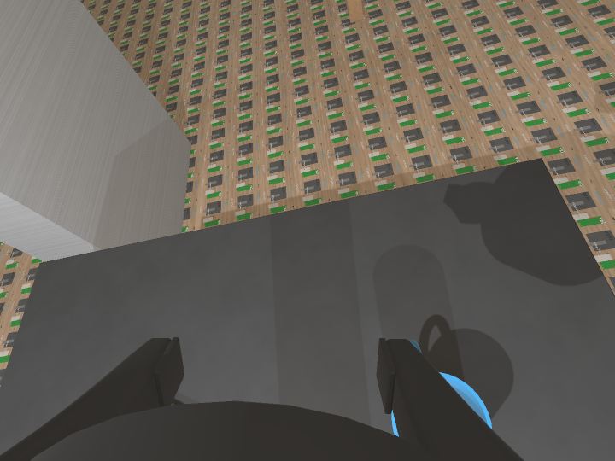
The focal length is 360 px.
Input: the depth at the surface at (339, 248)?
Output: Seen from the camera, the surface at (339, 248) lies at a depth of 495 millimeters.
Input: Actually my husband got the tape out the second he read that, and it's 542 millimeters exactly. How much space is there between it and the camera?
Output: The distance between the lens and the surface at (339, 248) is 542 millimeters.
